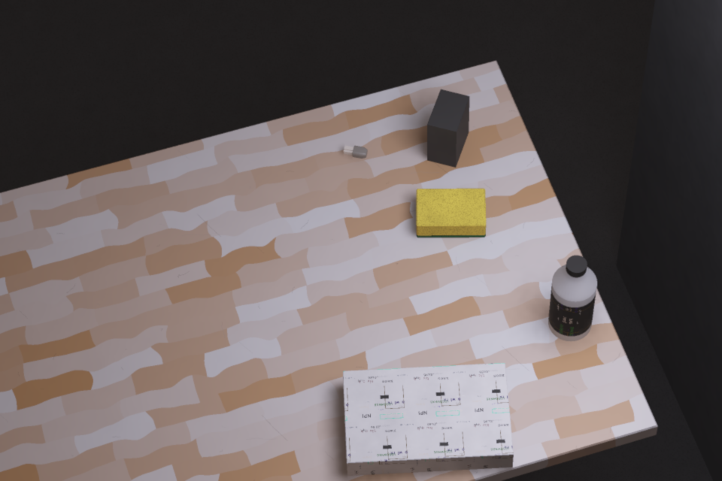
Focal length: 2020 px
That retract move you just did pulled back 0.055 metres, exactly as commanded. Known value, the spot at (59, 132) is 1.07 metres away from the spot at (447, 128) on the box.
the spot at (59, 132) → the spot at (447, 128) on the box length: 1.07 metres
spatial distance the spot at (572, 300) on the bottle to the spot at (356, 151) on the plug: 0.38 metres
